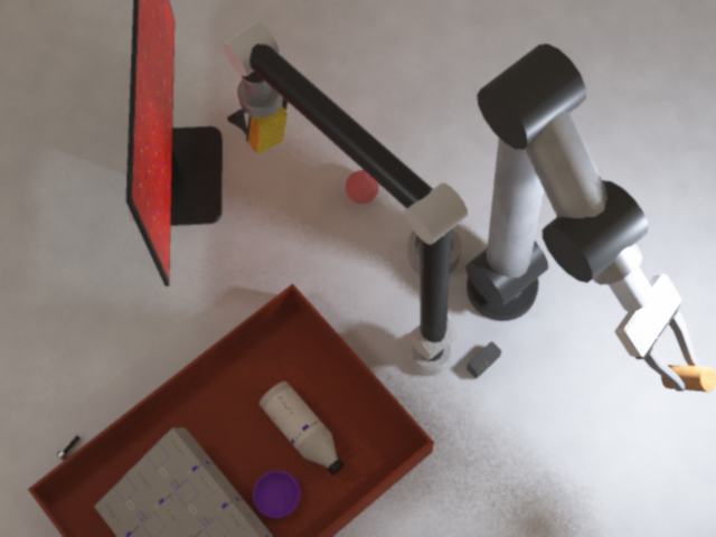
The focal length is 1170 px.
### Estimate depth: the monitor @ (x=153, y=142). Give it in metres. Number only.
2.05

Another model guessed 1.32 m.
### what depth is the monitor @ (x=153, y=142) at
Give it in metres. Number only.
2.05

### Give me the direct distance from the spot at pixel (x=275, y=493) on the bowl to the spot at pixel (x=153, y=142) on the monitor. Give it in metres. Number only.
0.66

